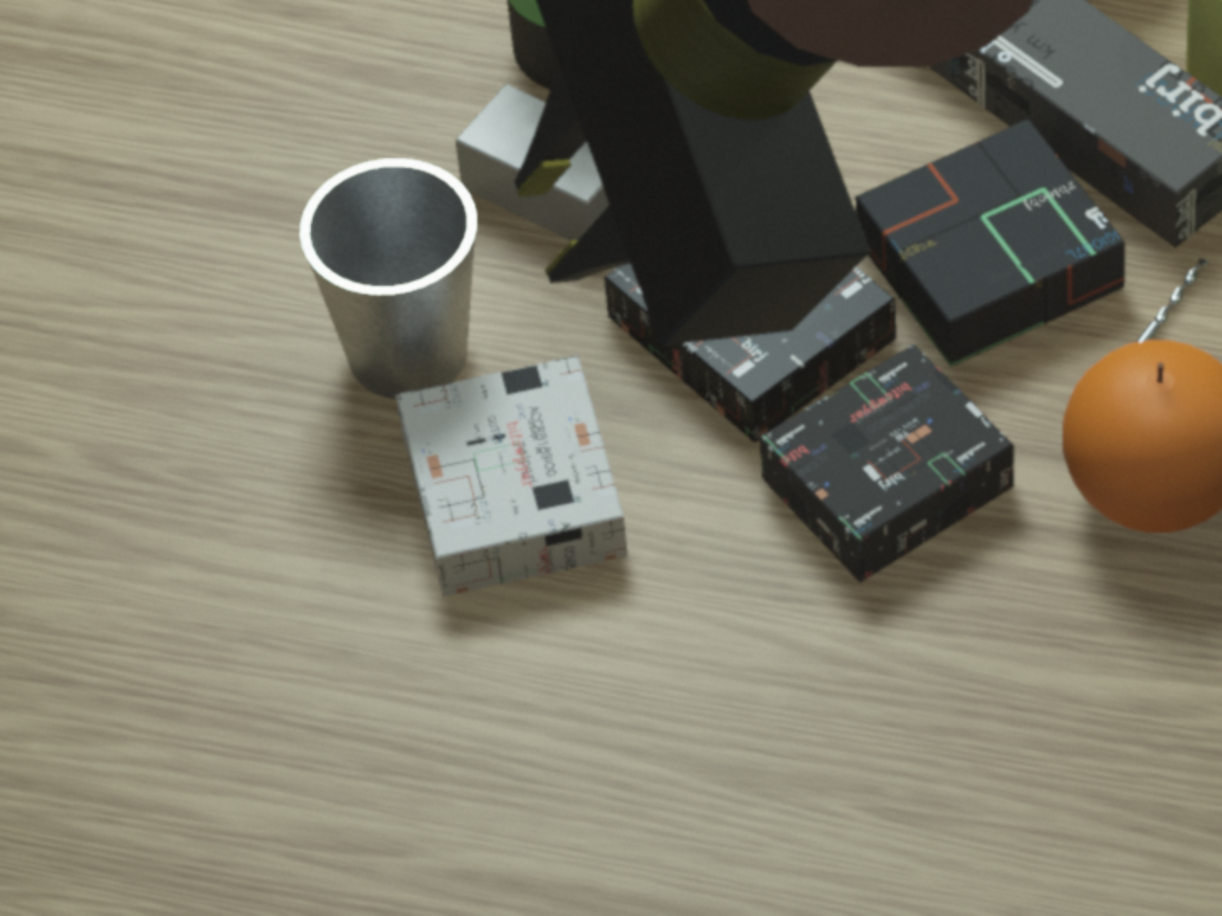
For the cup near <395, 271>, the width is 0.06 m.
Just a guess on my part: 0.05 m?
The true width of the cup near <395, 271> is 0.06 m.
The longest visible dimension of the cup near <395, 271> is 0.09 m.
